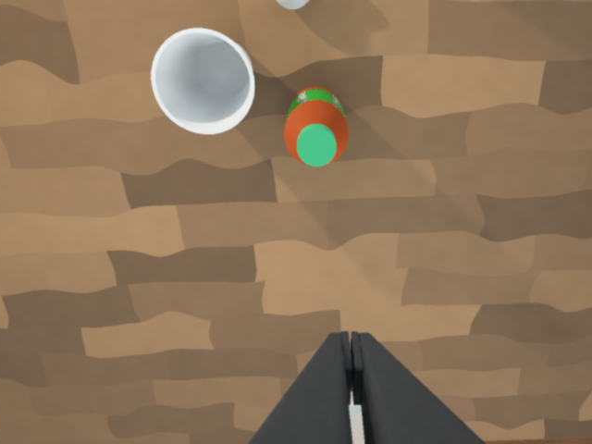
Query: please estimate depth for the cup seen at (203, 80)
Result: around 456 millimeters
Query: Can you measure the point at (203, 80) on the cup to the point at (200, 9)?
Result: around 62 millimeters
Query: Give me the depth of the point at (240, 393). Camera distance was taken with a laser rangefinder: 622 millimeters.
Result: 622 millimeters
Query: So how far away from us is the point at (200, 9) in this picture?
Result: around 435 millimeters
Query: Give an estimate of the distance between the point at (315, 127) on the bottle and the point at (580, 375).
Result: around 504 millimeters
